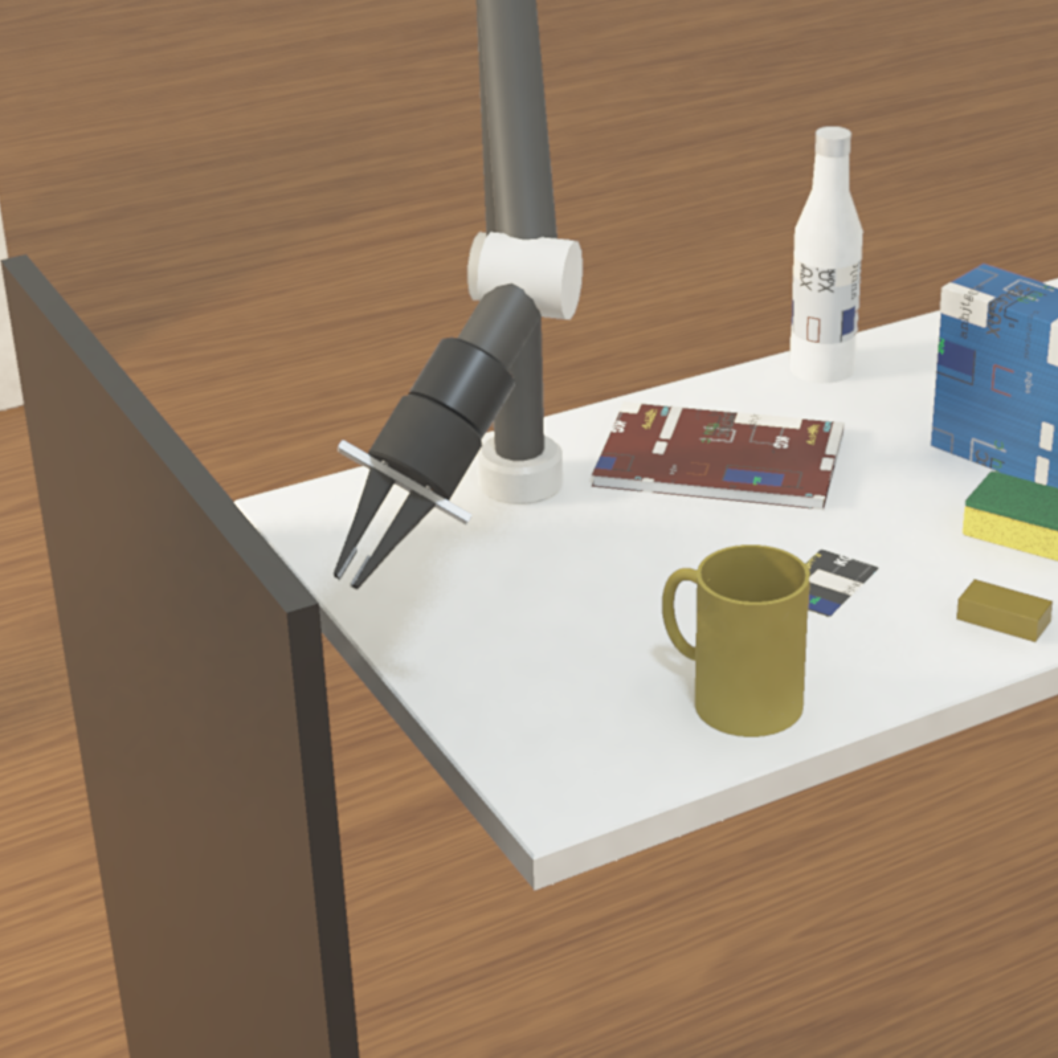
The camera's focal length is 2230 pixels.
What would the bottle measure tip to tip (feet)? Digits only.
0.8
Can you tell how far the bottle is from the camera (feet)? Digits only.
6.5
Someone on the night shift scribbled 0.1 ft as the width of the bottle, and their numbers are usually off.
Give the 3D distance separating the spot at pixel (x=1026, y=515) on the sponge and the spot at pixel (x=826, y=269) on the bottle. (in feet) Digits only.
1.1
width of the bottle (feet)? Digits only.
0.2
